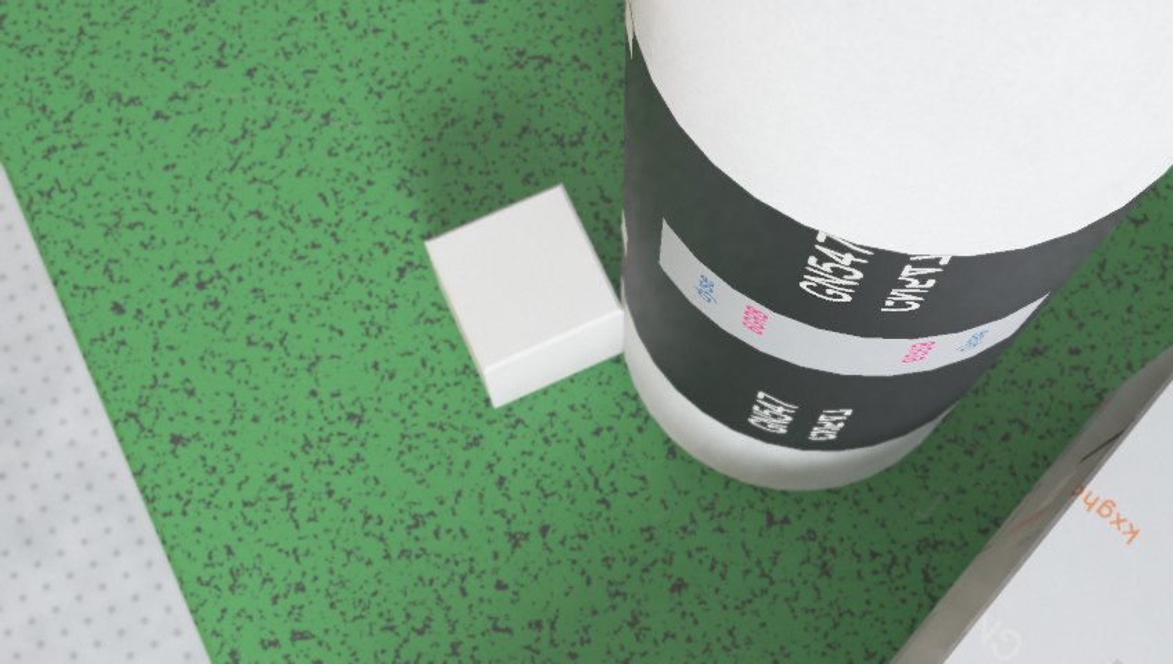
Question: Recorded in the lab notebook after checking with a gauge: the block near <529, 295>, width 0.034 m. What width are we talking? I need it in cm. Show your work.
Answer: Actual size ≈ 3.4 cm (from the question)
So the width is 3.4 cm.
